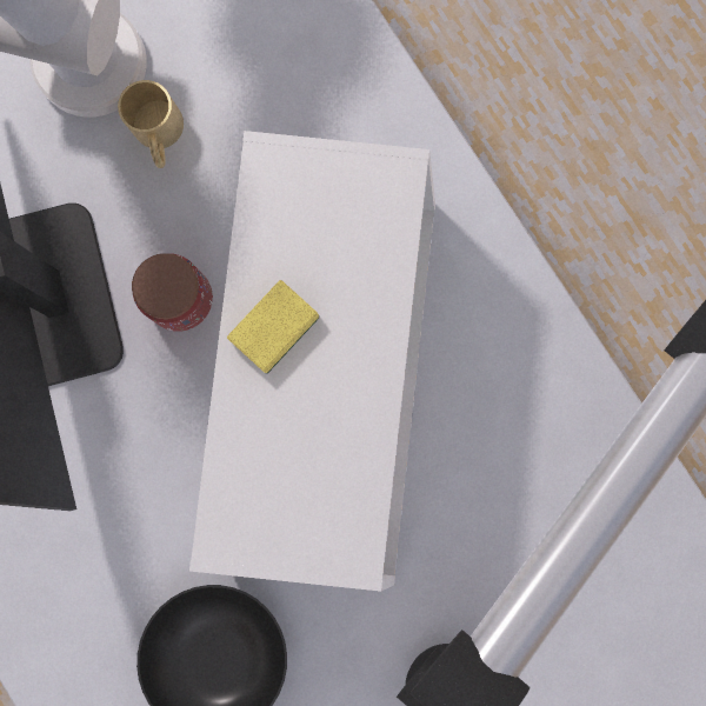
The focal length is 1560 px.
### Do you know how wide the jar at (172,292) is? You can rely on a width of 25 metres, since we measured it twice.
It looks closer to 0.11 metres, so I'd double-check that 25 metres.

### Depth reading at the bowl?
1.91 metres

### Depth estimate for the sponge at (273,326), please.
1.66 metres

